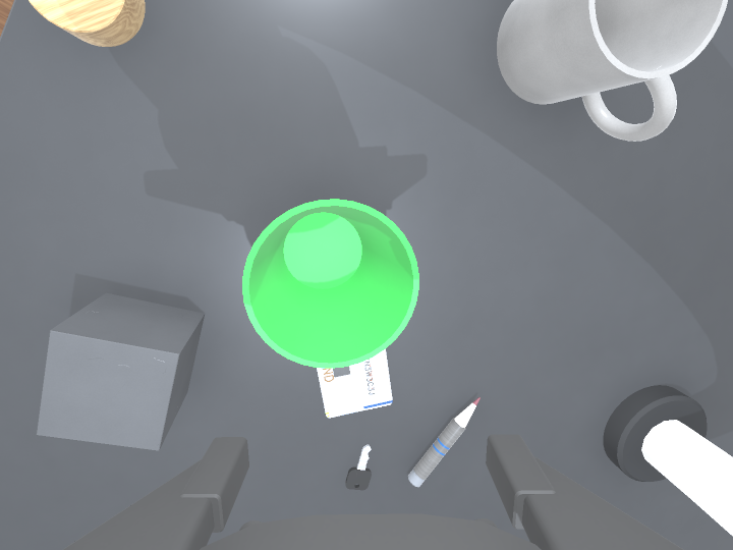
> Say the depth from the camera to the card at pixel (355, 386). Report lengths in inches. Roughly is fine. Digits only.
12
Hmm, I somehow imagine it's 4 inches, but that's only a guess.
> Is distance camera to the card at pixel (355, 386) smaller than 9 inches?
no
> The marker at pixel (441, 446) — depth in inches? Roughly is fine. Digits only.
13
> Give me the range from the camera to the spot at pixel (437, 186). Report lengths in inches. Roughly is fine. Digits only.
11
